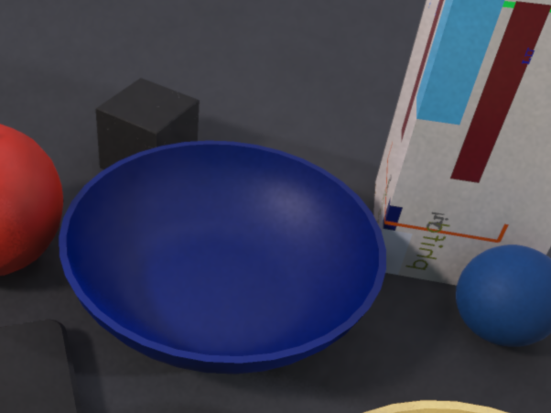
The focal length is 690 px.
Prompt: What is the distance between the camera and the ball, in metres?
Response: 0.272 m

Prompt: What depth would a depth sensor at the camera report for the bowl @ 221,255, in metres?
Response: 0.331 m

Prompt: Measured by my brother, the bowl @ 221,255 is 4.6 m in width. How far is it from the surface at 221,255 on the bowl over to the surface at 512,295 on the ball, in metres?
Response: 0.126 m

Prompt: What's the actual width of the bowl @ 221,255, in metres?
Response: 4.6 m can't be right. It looks like about 0.133 m.

